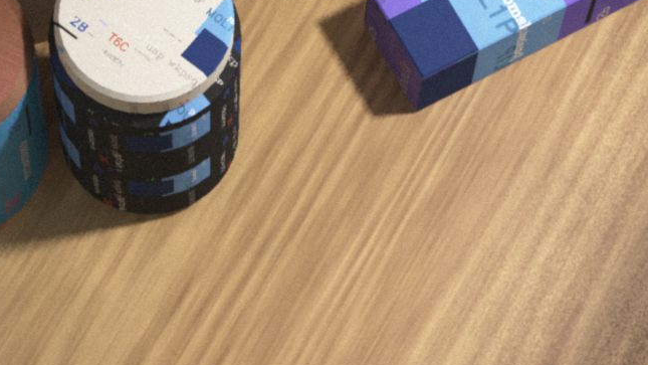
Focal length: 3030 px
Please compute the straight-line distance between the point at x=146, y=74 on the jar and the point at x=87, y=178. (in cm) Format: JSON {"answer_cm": 10.4}
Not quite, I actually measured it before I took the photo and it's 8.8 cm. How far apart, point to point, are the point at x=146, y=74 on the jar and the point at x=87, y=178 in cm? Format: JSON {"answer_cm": 8.8}
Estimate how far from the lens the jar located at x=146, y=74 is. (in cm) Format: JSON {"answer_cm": 94}
